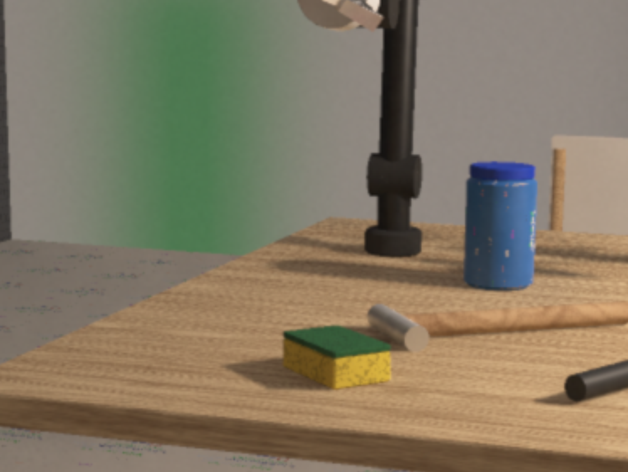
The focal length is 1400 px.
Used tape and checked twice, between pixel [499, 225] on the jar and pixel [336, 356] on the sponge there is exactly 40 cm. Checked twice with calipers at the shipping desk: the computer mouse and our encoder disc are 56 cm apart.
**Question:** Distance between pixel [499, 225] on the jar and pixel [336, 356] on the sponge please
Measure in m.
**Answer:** 0.4 m

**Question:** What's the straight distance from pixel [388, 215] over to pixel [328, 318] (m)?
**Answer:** Straight line: 0.33 m.

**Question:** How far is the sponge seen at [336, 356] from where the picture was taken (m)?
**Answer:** It's 1 m away.

